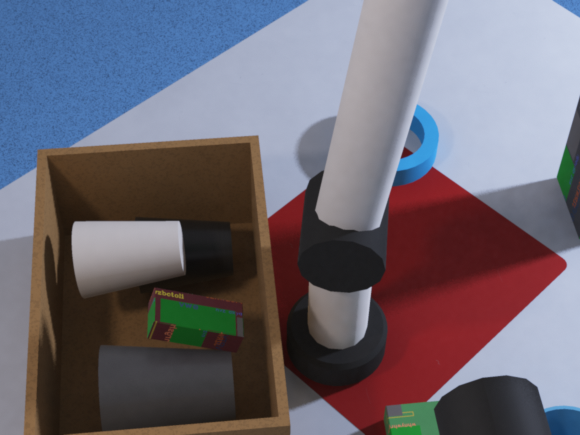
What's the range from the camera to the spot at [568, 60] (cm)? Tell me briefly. In camera coordinates, the spot at [568, 60] has a depth of 131.5 centimeters.
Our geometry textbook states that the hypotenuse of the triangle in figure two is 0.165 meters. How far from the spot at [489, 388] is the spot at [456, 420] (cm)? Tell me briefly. Straight-line distance, the spot at [456, 420] to the spot at [489, 388]: 2.7 centimeters.
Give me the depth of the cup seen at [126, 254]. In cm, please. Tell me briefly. The z-distance from the camera to the cup seen at [126, 254] is 99.7 centimeters.
